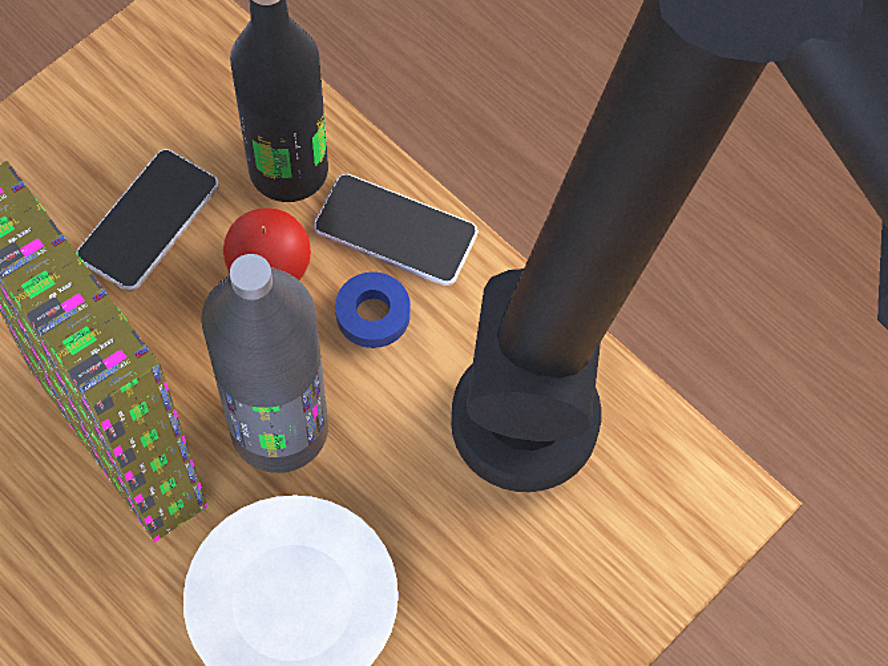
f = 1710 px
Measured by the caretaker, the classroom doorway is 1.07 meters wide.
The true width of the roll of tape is 0.07 meters.
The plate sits 1.48 meters from the camera.
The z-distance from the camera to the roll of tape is 1.58 meters.
